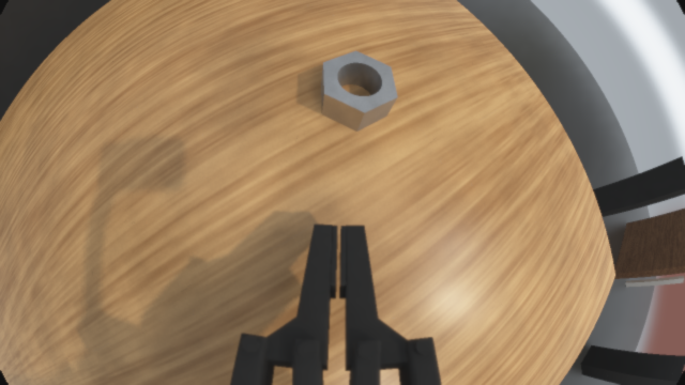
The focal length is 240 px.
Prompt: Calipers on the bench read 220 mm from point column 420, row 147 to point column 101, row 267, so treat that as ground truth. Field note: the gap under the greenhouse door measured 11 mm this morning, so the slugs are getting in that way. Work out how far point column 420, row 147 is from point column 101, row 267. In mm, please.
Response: Using the given value, 220 mm.

